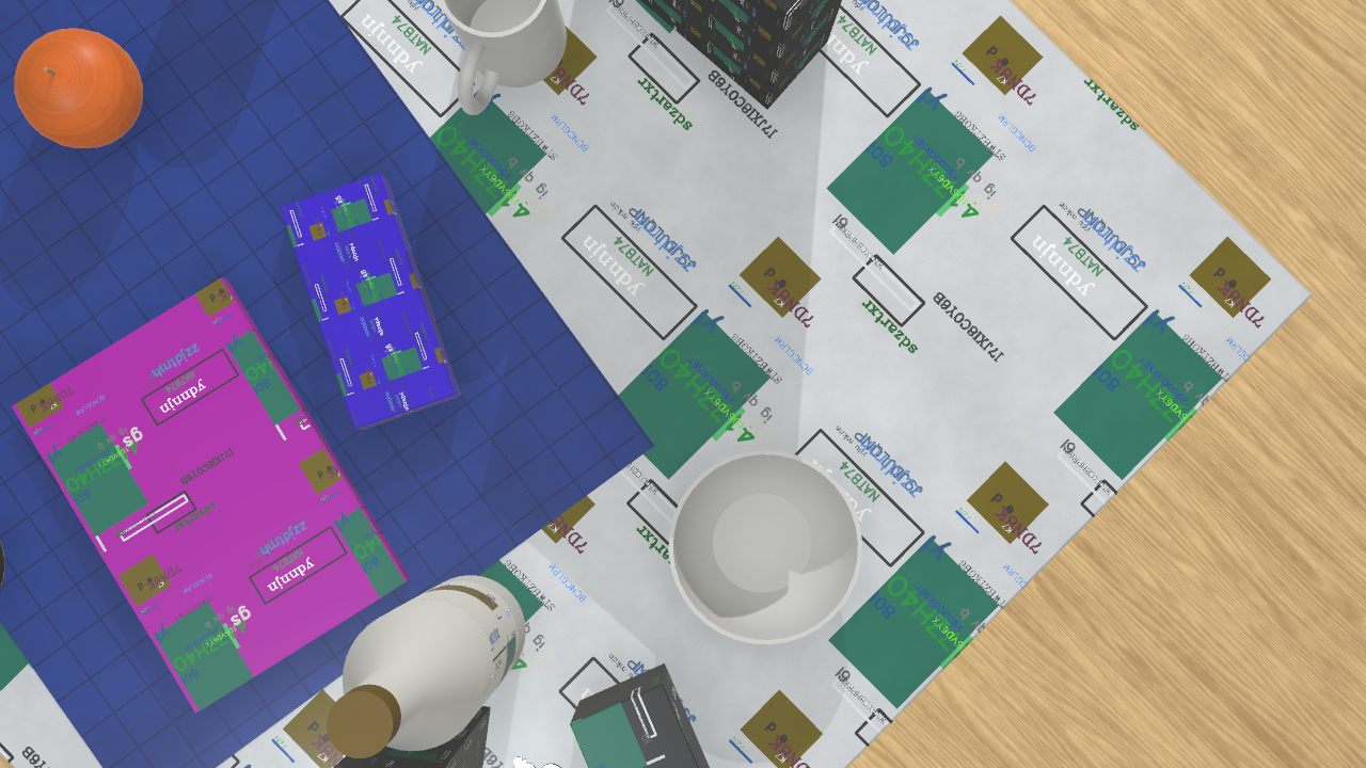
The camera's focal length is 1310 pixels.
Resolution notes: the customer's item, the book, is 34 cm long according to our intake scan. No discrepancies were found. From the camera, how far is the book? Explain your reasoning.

Real size = 34.0 cm (given)
Edge pixels: (117, 342), (303, 646)
Size in the image = sqrt((303 - 117)^2 + (646 - 342)^2) = 356 px
Depth = focal length * real size / size in the image = 1310 * 34.0 / 356 = 125.1 cm
